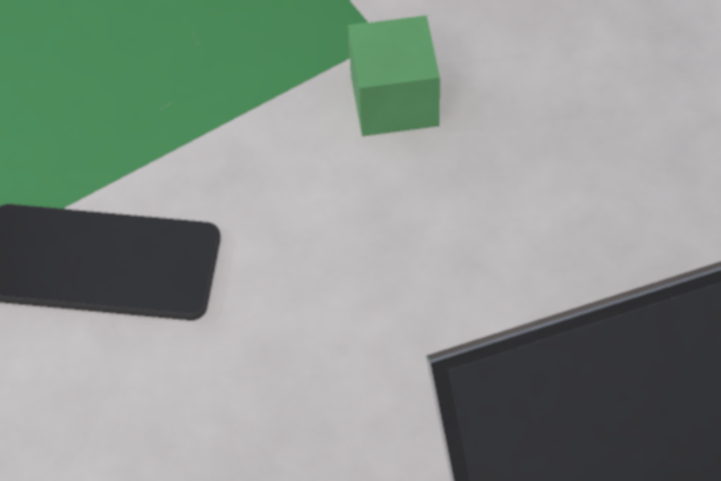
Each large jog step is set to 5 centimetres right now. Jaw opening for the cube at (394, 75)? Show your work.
Distance from the camera ≈ 132.6 cm
Edges: (351, 81), (437, 69)
Size in pixels = √((437 − 351)² + (81 − 69)²) = 87 px
Focal length ≈ 1990 px
True size = distance from the camera × size in pixels / focal length = 132.6 × 87 / 1990 = 5.8 cm
